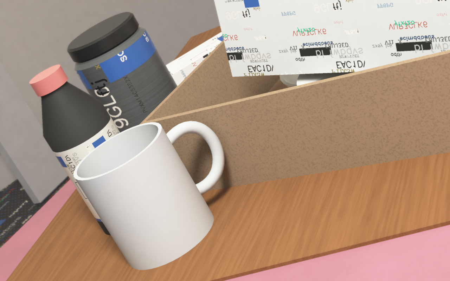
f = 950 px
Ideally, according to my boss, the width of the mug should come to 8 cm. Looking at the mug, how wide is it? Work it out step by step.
Depth: about 75.5 cm
Opposite edges: (103, 223), (222, 148)
Span in the image = sqrt((222 - 103)^2 + (223 - 148)^2) = 141 px
Actual span = depth * span in the image / focal length = 75.5 * 141 / 950 = 11.2 cm
